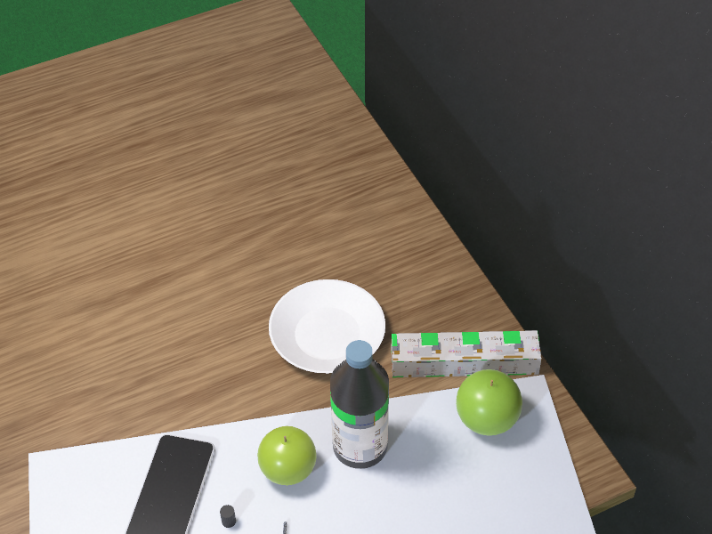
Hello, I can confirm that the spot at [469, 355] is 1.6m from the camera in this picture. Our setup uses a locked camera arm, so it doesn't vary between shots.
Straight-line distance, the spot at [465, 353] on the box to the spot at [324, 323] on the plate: 0.2m.
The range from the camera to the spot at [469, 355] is 1.6m.
